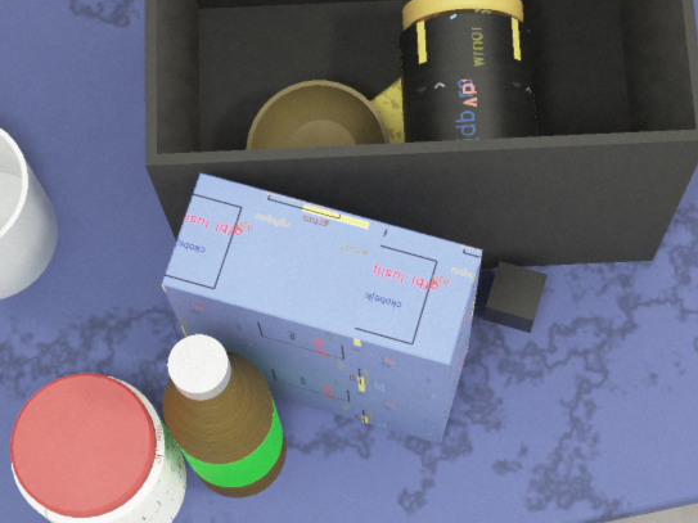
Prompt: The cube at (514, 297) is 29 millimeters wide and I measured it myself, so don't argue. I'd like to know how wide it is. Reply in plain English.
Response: For the cube at (514, 297), the width is 29 millimeters.

